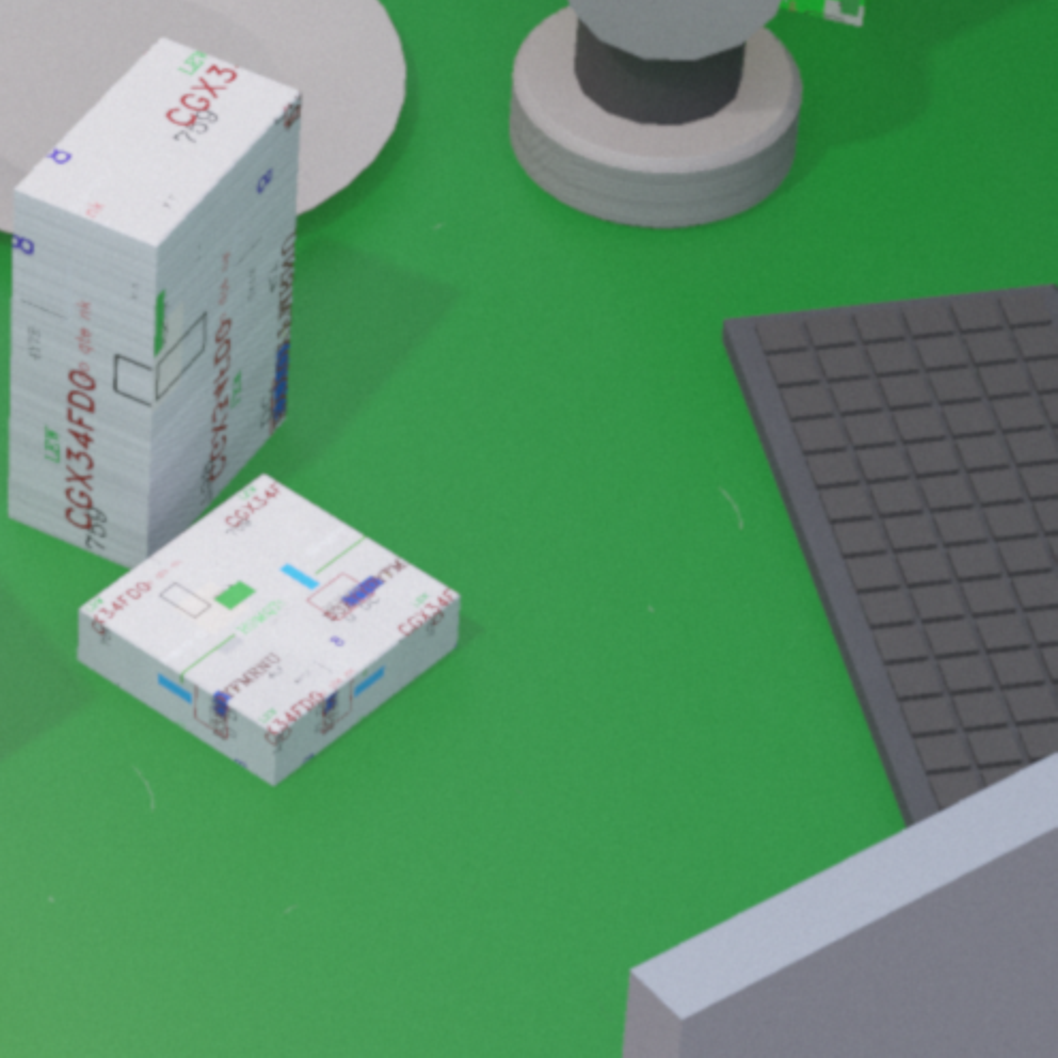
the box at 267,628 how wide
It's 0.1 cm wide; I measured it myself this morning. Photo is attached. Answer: About 0.1 metres, going by the photo. Is 0.1 cm a typo?
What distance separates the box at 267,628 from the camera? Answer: 2.72 metres
